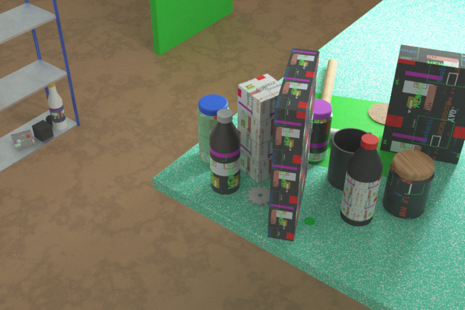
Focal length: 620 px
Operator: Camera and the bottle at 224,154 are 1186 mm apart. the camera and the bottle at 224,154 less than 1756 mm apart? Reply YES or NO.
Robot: YES.
